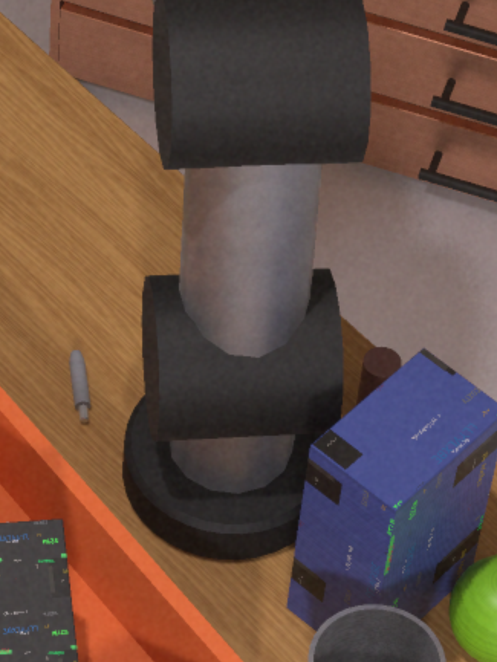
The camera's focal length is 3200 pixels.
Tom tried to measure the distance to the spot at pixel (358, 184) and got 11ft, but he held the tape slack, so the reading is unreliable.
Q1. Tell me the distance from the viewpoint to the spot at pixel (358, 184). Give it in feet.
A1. about 10ft

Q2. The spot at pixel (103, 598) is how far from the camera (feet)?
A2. about 6.1ft

